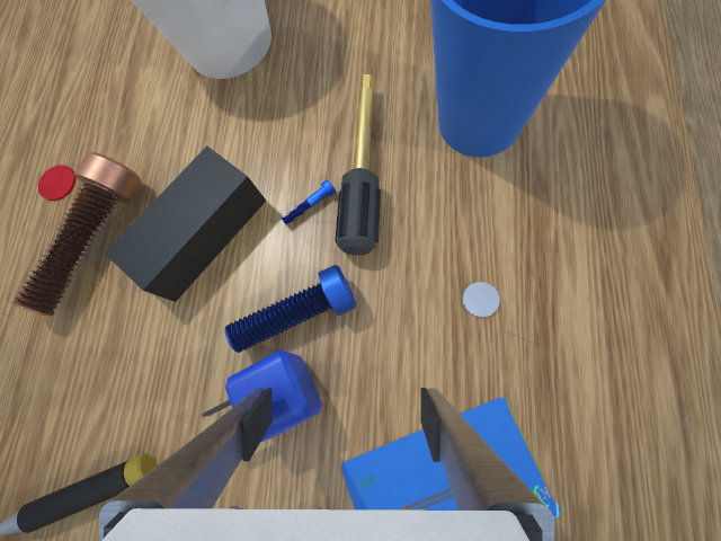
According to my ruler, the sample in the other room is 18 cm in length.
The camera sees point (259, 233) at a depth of 23.1 cm.
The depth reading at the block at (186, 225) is 20.5 cm.
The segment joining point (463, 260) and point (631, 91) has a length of 14.1 cm.
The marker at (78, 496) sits 18.9 cm from the camera.
